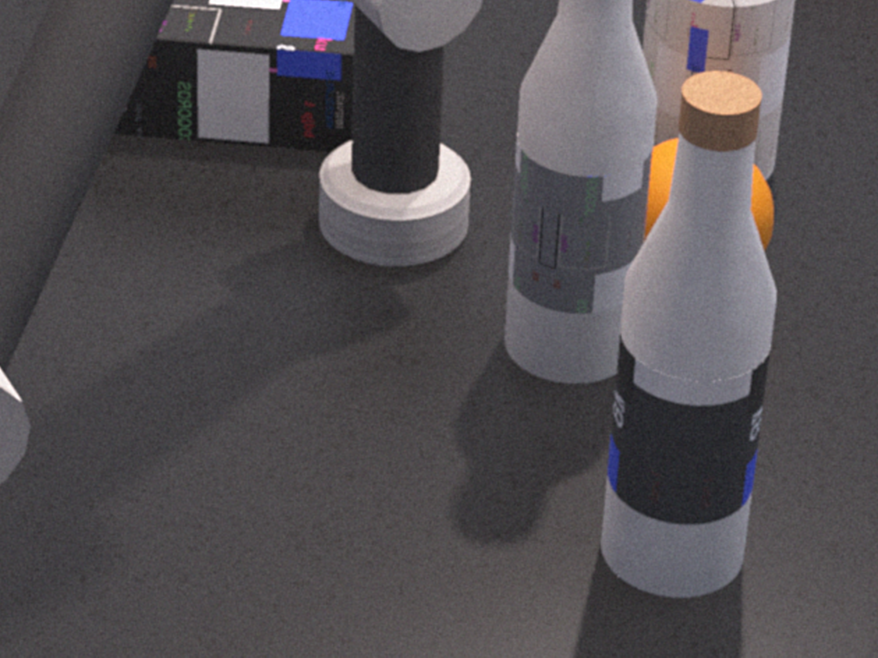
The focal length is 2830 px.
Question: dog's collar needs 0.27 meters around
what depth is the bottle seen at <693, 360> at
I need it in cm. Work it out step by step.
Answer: Actual size ≈ 5.9 cm
Edge pixels: (620, 326), (770, 341)
Size in pixels = sqrt((770 - 620)^2 + (341 - 326)^2) = 151 px
Distance = focal length * actual size / size in pixels = 2830 * 5.9 / 151 = 110.6 cm
